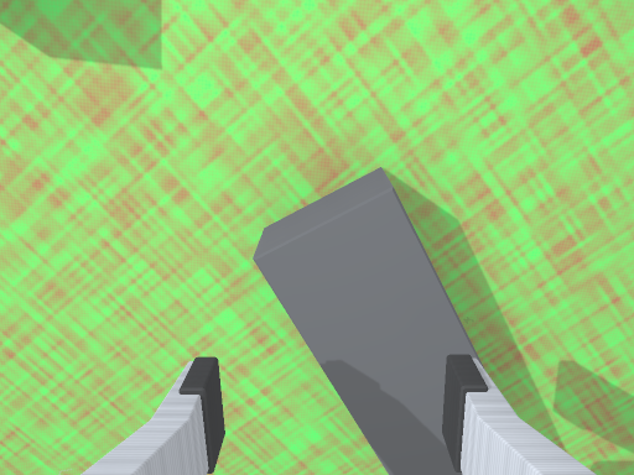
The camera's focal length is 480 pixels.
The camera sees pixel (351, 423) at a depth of 226 millimeters.
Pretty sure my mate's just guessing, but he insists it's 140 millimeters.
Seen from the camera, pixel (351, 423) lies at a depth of 226 millimeters.
